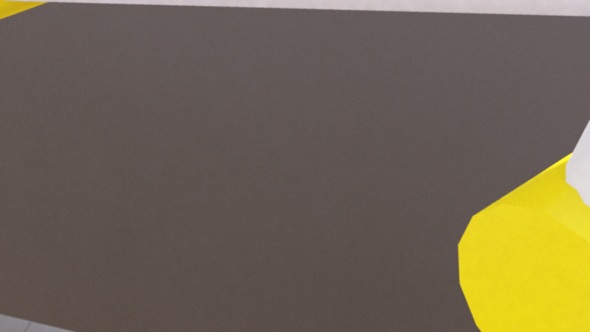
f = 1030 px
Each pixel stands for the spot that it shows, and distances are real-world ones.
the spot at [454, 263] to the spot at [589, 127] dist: 18.7 inches
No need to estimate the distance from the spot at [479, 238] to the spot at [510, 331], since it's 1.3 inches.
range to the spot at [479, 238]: 12.7 inches
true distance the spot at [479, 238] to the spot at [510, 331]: 1.3 inches
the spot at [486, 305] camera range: 13.2 inches
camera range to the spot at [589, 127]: 11.9 inches
